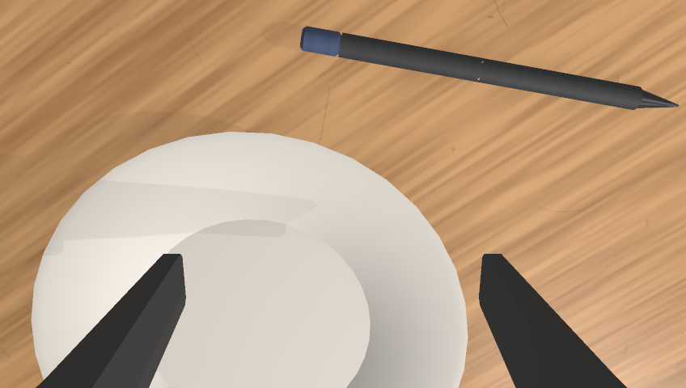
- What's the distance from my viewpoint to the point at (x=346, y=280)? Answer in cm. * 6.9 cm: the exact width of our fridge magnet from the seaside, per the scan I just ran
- 20.5 cm.
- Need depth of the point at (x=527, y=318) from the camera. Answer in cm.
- 12.8 cm.
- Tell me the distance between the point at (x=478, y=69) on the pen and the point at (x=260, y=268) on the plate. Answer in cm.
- 9.8 cm.
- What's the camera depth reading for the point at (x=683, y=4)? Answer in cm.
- 18.3 cm.
